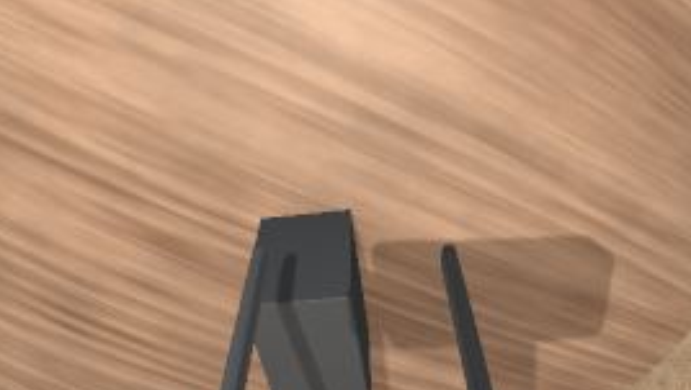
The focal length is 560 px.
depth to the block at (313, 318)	17.7cm
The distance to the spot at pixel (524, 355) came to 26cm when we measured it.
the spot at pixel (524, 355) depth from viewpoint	26cm
